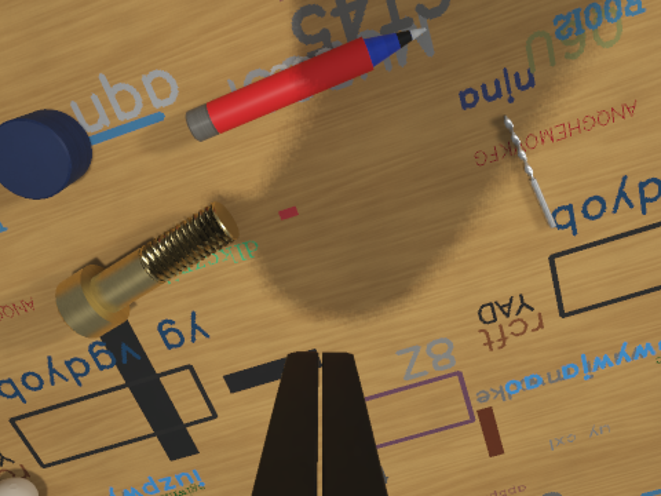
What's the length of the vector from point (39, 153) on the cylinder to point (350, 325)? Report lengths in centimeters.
16.2
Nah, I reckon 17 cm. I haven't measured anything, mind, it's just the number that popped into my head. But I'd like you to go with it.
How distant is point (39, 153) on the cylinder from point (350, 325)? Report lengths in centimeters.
16.2
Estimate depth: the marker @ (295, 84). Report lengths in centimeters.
22.6
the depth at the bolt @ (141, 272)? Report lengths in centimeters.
24.3
